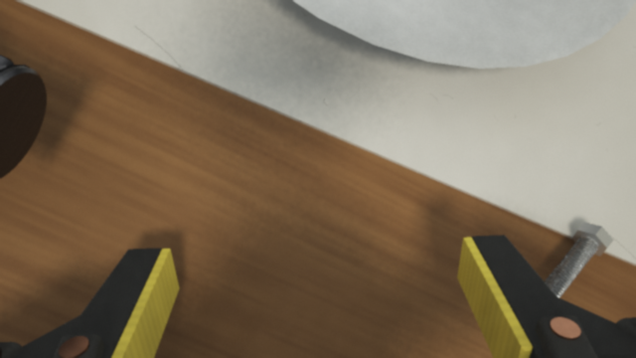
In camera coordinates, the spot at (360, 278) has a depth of 12.7 centimetres.
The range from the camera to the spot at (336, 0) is 12.3 centimetres.
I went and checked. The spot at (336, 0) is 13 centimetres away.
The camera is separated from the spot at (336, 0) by 13 centimetres.
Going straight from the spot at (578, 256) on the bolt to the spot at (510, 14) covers 8.4 centimetres.
